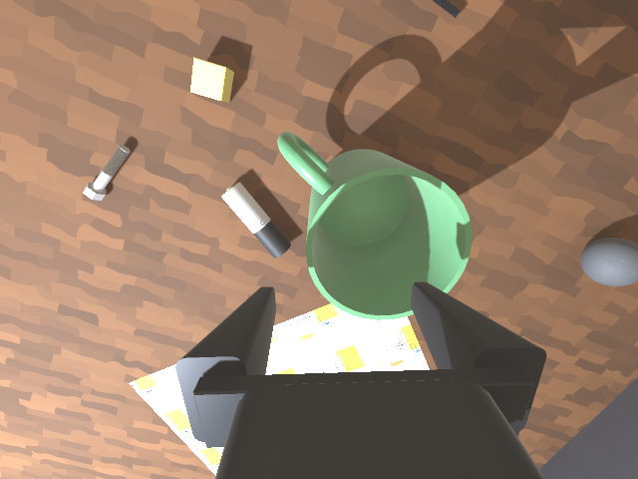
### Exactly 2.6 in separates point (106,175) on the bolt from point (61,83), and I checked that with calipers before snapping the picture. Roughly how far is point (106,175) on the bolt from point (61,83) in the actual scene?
2.6 in

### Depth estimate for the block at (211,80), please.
7.3 in

